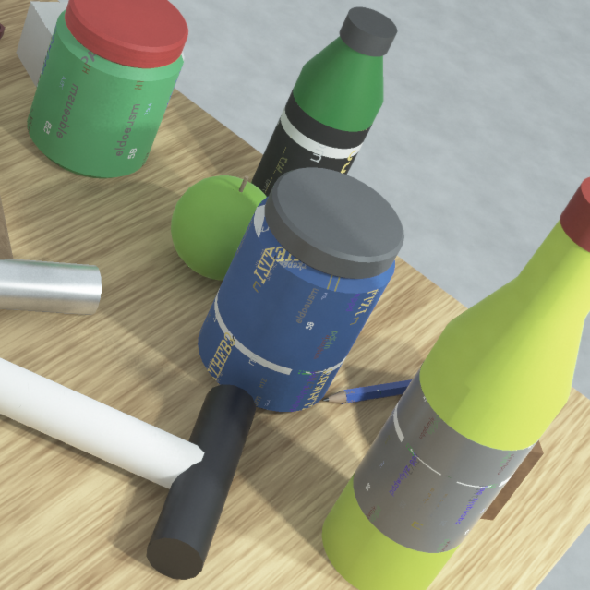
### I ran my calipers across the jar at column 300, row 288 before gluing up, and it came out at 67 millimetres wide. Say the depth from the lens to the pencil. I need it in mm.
approx. 674 millimetres

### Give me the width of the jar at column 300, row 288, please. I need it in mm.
67 millimetres

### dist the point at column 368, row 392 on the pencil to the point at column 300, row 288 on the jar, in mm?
approx. 101 millimetres

